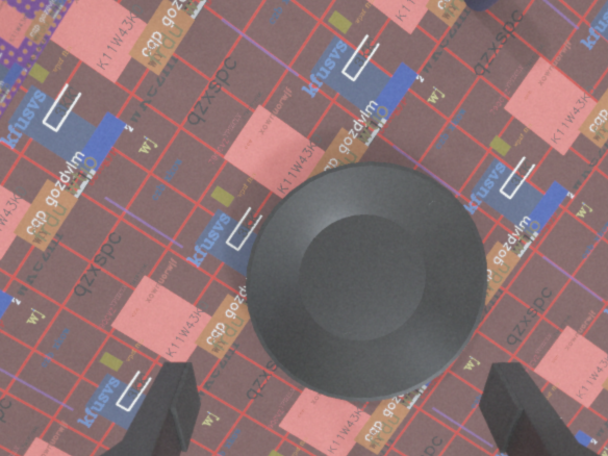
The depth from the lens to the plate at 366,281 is 278mm.
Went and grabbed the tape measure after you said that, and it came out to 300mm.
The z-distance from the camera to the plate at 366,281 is 300mm.
